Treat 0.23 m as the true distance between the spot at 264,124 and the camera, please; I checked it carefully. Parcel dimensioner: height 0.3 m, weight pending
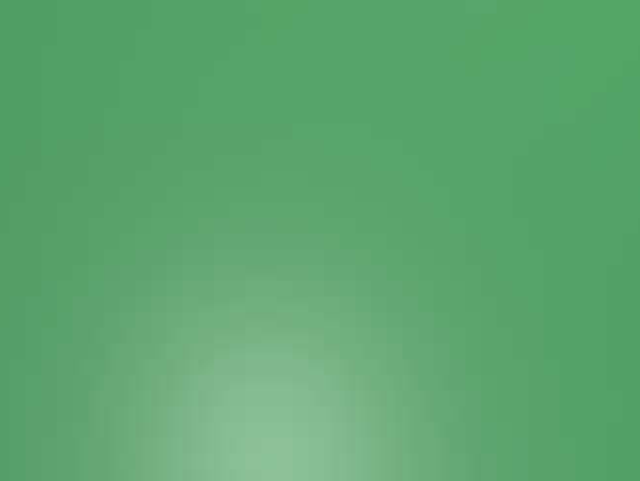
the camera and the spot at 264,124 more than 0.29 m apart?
no

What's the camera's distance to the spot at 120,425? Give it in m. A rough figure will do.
0.26

